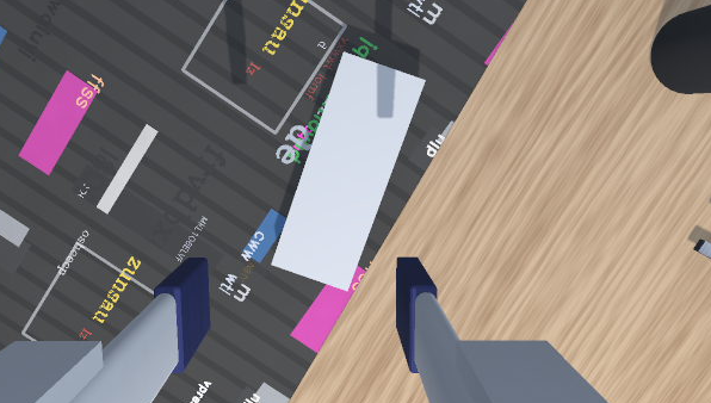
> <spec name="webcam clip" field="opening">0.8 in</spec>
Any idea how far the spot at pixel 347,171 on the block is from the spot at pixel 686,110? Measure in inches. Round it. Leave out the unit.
7
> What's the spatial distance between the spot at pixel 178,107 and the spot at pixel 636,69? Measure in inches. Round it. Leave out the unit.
9
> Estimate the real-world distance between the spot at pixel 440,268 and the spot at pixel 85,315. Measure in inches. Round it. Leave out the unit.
8
